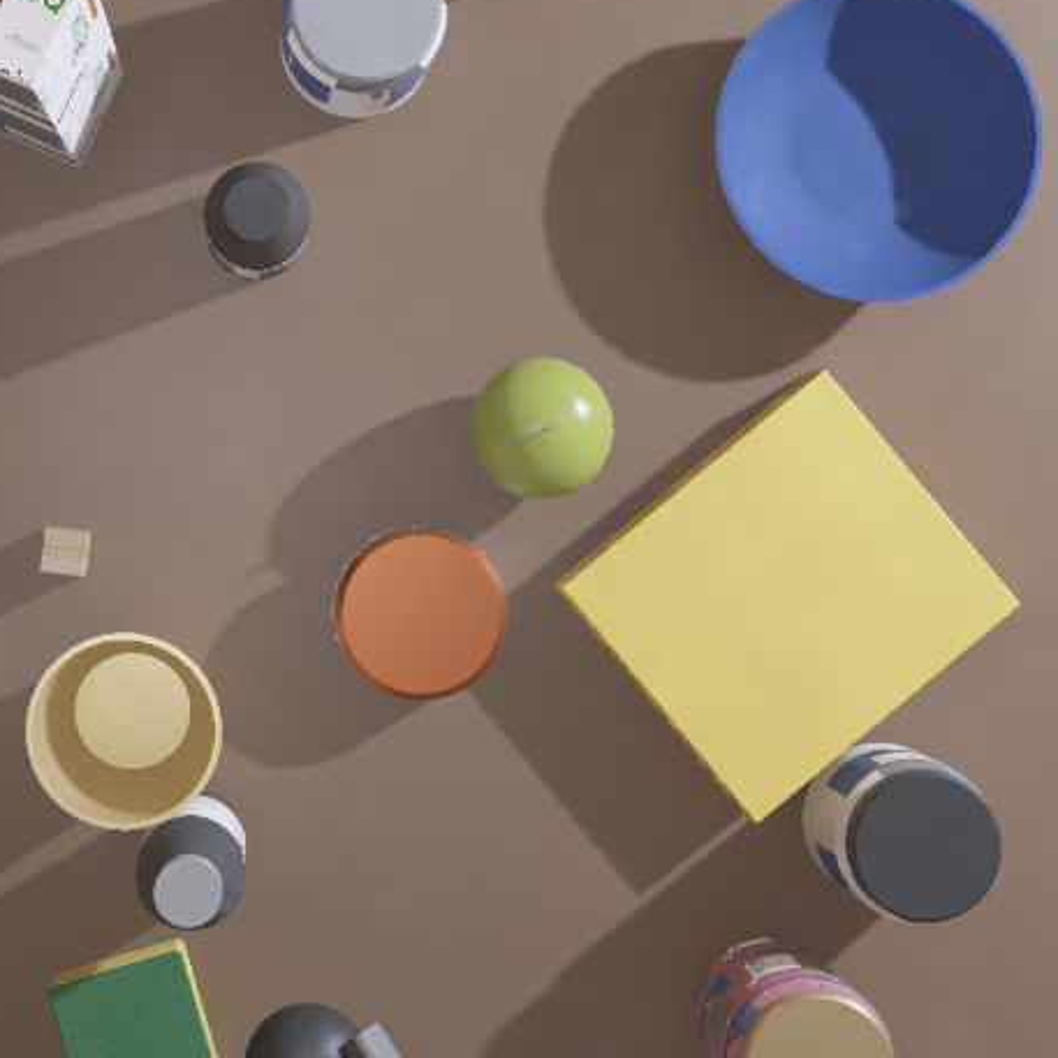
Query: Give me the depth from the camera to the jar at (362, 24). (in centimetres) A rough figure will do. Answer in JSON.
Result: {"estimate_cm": 119}
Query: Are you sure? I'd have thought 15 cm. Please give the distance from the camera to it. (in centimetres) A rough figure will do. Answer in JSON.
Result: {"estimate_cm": 119}
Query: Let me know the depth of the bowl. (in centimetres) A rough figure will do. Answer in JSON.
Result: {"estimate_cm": 130}
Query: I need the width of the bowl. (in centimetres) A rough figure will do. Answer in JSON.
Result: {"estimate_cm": 16}
